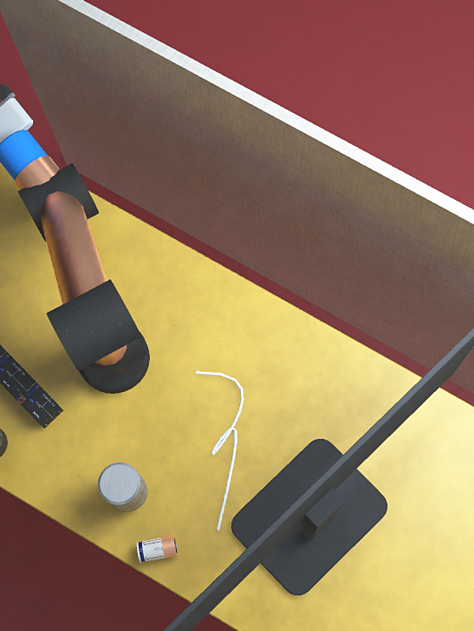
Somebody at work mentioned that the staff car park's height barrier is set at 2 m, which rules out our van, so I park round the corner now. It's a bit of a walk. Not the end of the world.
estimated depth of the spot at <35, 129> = 2.82 m
